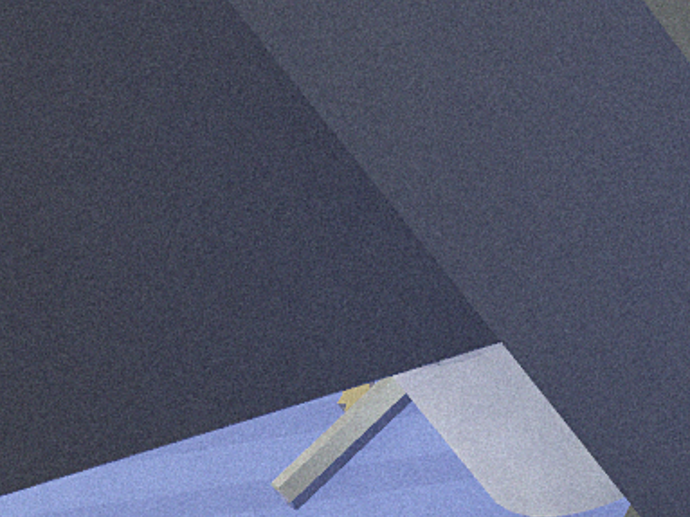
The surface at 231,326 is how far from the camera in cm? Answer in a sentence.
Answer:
The surface at 231,326 sits about 63.9 centimeters away.
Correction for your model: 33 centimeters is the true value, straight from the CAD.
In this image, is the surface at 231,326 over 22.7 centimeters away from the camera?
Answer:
Yes
